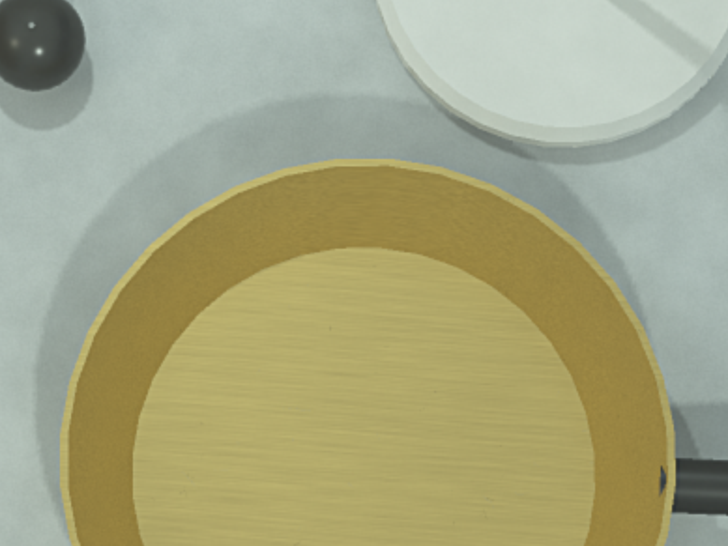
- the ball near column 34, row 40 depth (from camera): 1.3 m
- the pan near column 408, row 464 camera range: 1.3 m
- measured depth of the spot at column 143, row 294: 1.3 m
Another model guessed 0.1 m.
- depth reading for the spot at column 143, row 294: 1.3 m
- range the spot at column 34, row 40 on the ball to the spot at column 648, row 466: 0.3 m
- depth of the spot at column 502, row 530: 1.3 m
